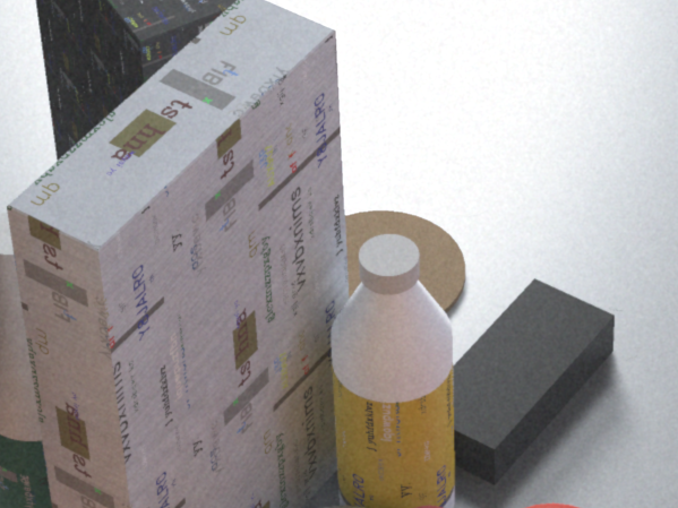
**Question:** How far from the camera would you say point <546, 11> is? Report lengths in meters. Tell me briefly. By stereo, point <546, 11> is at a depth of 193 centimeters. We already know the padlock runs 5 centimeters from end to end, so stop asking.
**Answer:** 1.93 meters.

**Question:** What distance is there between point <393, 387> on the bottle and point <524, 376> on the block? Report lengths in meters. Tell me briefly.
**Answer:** 0.15 meters

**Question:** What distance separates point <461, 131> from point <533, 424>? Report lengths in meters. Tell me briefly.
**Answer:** 0.26 meters

